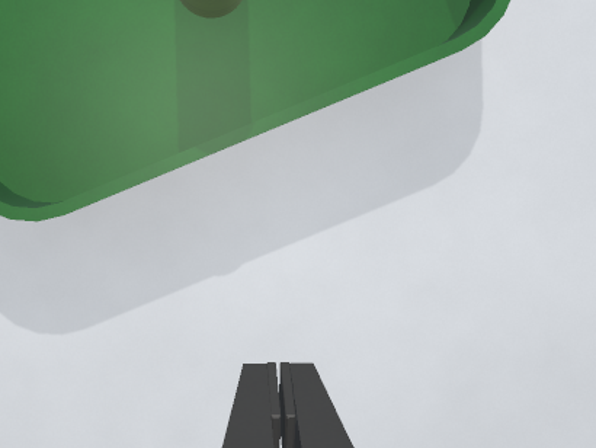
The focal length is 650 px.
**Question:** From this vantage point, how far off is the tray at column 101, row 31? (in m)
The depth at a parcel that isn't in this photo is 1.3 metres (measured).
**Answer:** Its depth is about 0.22 metres.

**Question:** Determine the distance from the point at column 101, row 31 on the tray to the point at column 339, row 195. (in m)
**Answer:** Looks like 0.1 metres.

